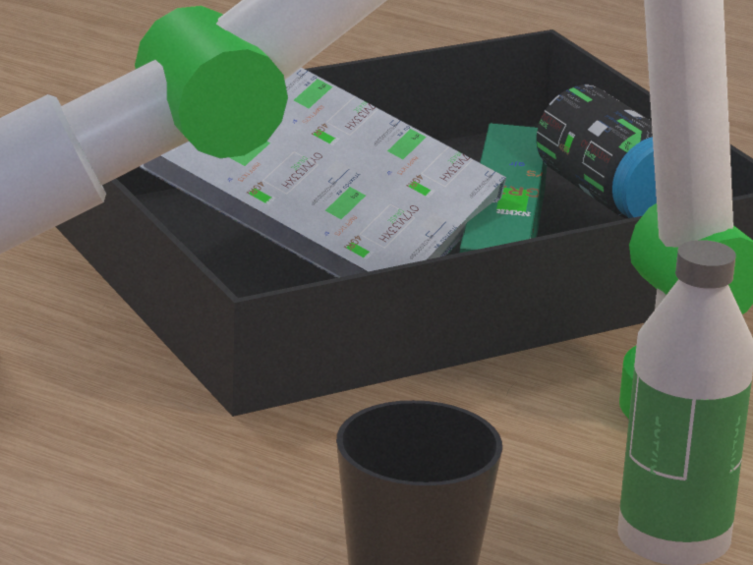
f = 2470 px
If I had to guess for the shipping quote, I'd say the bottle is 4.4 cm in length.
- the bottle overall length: 17.9 cm
